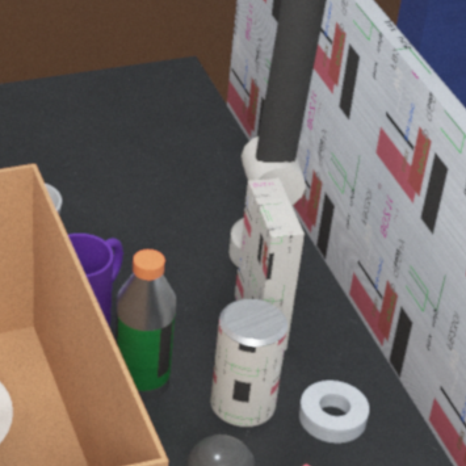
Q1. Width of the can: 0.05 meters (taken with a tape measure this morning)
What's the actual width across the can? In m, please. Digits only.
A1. 0.05

